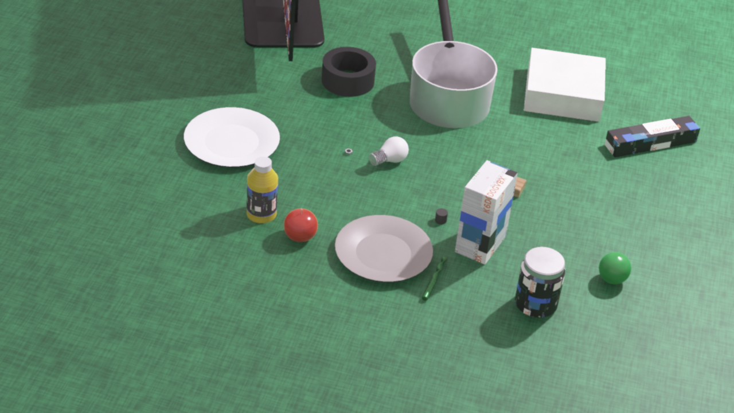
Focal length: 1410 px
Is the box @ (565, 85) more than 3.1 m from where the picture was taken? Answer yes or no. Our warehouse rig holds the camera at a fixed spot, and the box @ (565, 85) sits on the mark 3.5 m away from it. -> yes
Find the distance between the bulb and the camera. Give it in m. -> 3.28 m
